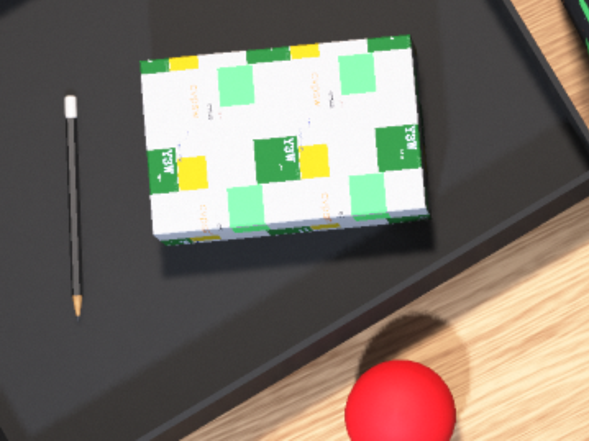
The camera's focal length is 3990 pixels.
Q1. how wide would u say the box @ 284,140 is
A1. Around 0.11 m.

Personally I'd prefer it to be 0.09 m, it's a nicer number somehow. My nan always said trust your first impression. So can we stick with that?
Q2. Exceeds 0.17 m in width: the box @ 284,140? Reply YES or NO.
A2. NO.

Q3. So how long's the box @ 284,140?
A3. Around 0.16 m.

